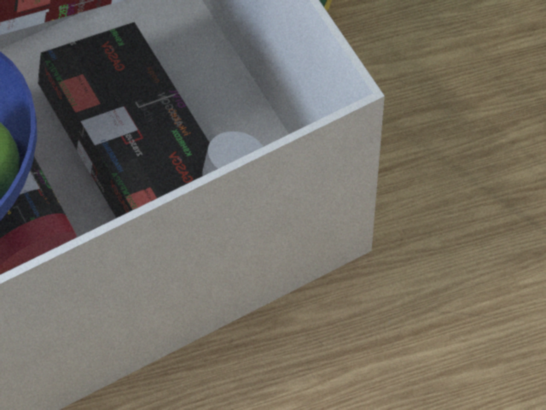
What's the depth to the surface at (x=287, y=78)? 52.3 in.
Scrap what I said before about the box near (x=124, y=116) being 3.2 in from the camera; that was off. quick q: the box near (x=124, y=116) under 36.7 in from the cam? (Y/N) N.
